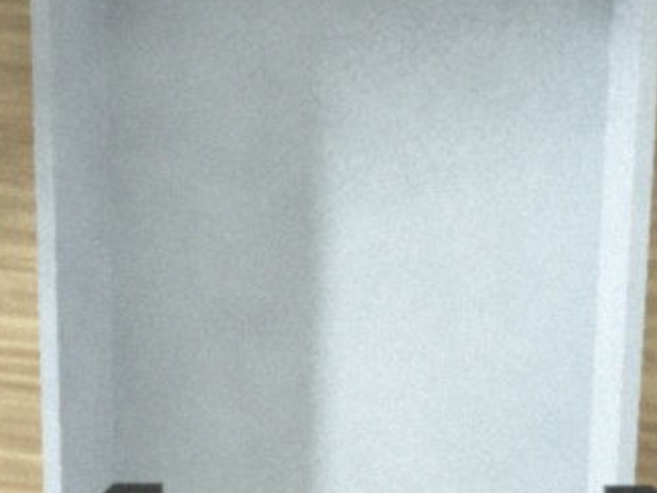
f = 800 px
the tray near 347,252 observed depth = 254 millimeters
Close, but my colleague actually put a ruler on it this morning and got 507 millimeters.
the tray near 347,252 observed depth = 507 millimeters
